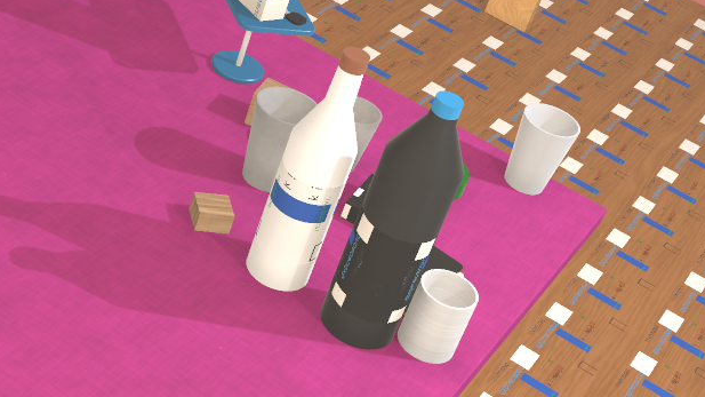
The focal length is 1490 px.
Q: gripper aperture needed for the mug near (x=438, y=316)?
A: 7 centimeters
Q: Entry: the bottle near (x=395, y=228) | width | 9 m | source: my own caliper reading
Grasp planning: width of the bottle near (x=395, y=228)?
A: It looks closer to 9 centimeters, so I'd double-check that 9 m.
